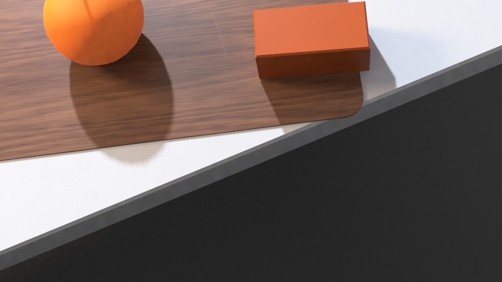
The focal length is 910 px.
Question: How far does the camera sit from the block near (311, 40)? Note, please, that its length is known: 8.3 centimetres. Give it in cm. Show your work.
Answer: Real size ≈ 8.3 cm (given)
Edge pixels: (255, 44), (368, 35)
Size in pixels = sqrt((368 - 255)^2 + (44 - 35)^2) = 113 px
Distance = focal length * real size / size in pixels = 910 * 8.3 / 113 = 66.8 cm
